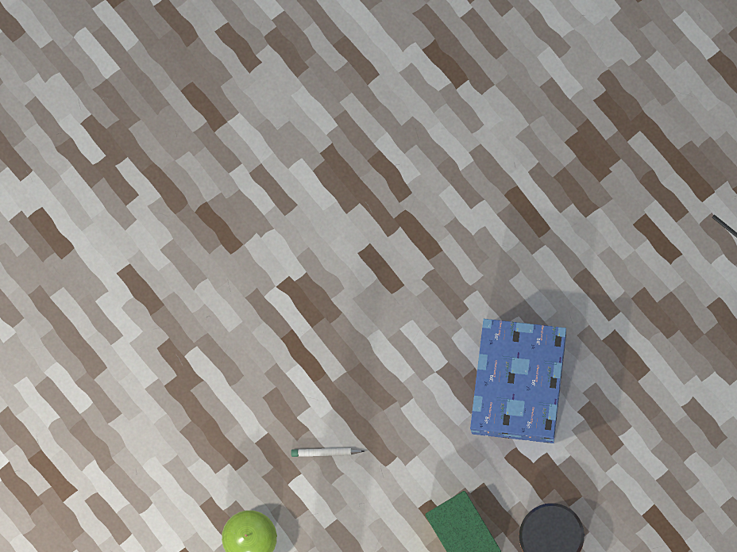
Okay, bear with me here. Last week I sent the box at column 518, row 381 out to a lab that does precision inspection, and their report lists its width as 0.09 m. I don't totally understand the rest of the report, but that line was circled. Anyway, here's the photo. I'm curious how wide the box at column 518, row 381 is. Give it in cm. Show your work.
Real span = 9.0 cm (as stated)
Answer: 9.0 cm
